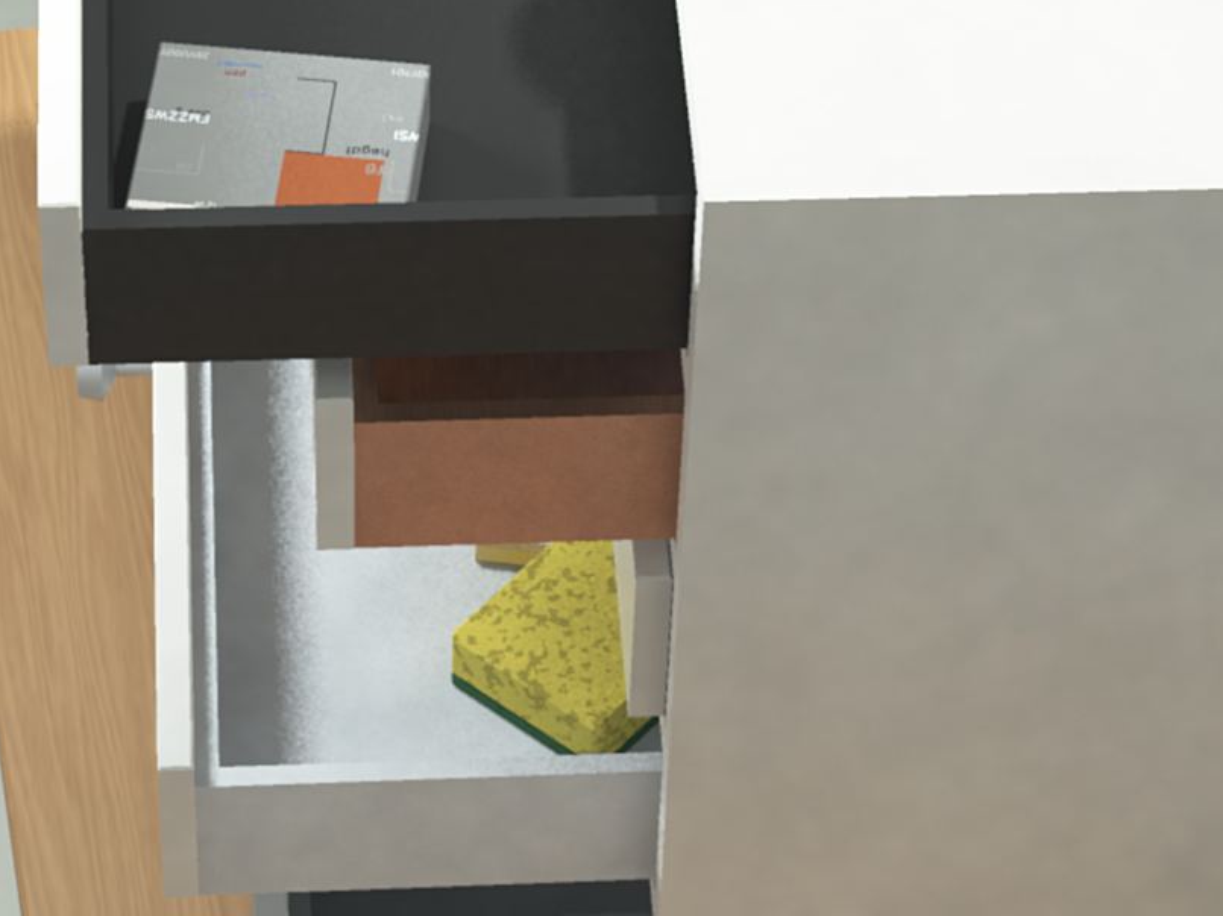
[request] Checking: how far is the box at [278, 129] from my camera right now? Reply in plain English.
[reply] The depth at the box at [278, 129] is 1.68 m.
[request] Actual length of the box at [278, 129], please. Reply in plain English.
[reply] The overall length of the box at [278, 129] works out to 0.09 m.
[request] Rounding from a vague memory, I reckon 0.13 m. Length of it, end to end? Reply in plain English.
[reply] The span of the box at [278, 129] along its longest direction is 0.09 m.
